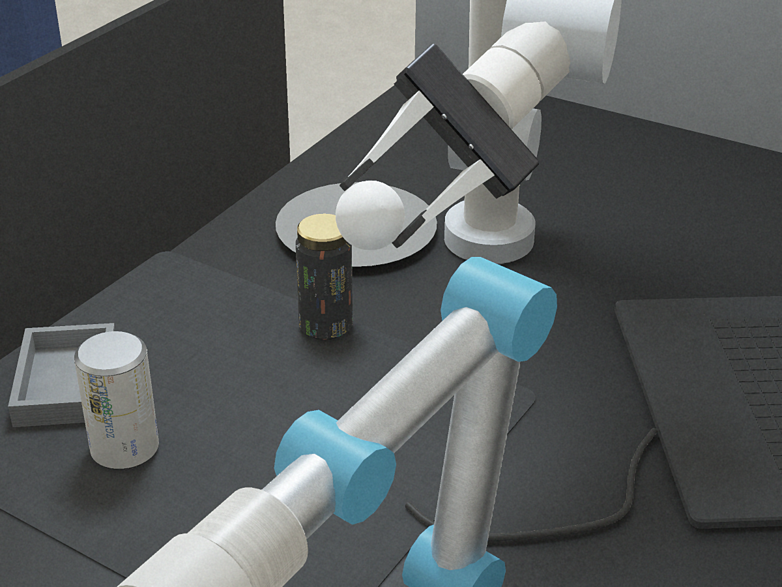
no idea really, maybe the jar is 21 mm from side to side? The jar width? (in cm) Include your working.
Distance ≈ 131.6 cm
Opposite edges: (297, 277), (351, 276)
Apparent size = √((351 - 297)² + (277 - 276)²) = 54 px
Focal length ≈ 1230 px
True size = distance × apparent size / focal length = 131.6 × 54 / 1230 = 5.8 cm
